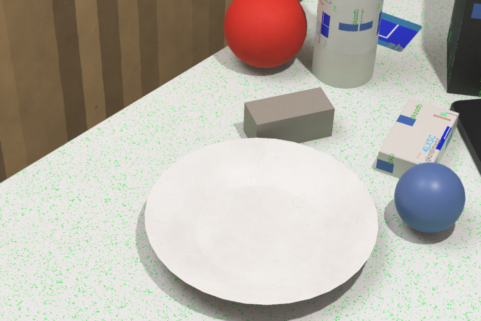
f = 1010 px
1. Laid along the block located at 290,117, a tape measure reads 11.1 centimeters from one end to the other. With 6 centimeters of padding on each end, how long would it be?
23.1 centimeters
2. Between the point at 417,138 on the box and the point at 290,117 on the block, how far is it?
15 centimeters
